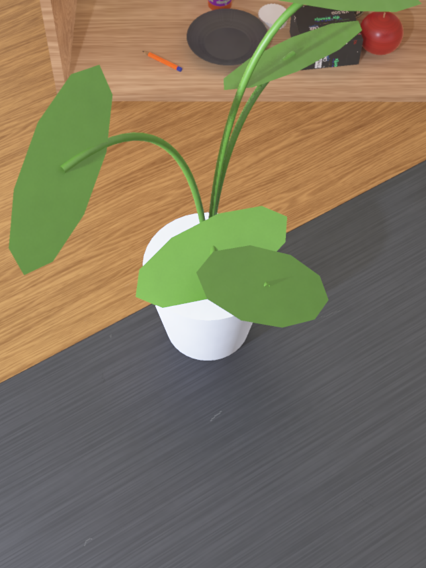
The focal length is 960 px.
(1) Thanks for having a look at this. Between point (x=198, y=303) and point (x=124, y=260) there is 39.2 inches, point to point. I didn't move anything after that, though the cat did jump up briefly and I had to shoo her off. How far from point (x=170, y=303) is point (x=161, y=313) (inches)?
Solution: 4.2 inches
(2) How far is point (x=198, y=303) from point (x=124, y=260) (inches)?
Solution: 39.2 inches
